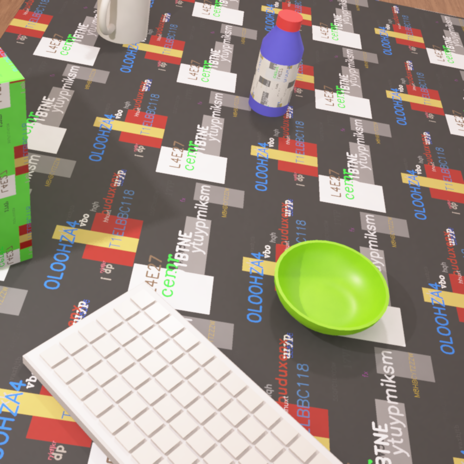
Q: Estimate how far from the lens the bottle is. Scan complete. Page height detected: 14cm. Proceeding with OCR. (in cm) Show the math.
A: Actual span ≈ 5.1 cm
Opposite edges: (258, 58), (298, 68)
Span in pixels = √((298 - 258)² + (68 - 58)²) = 41 px
Focal length ≈ 670 px
Depth = focal length · actual span / span in pixels = 670 · 5.1 / 41 = 83.3 cm
